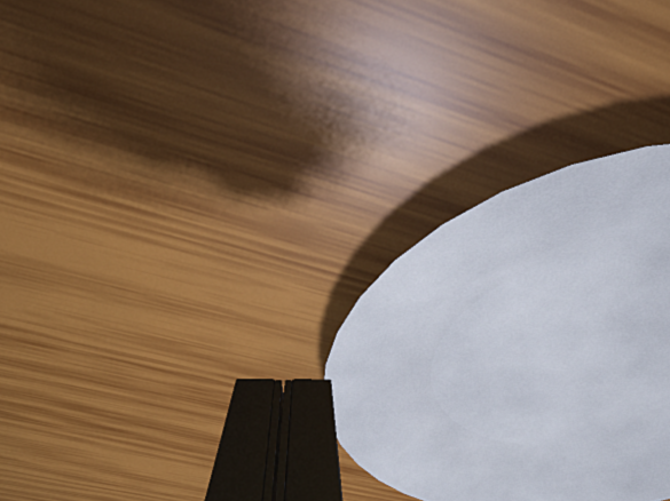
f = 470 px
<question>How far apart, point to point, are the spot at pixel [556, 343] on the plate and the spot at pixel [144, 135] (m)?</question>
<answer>About 0.182 m.</answer>
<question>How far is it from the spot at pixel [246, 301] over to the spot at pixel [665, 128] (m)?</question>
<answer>About 0.159 m.</answer>
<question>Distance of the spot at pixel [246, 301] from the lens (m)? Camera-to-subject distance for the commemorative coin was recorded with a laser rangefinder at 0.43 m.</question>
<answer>About 0.194 m.</answer>
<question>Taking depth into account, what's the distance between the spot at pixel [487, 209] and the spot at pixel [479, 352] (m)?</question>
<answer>About 0.086 m.</answer>
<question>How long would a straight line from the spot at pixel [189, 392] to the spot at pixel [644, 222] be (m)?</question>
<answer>About 0.207 m.</answer>
